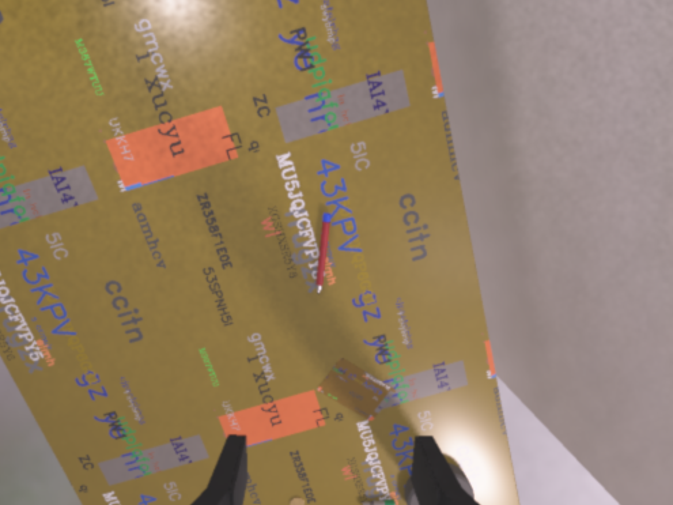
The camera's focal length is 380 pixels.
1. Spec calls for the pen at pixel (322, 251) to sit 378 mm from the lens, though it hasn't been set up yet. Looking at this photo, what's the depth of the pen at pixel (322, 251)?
420 mm.
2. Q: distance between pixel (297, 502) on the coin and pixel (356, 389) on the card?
186 mm.
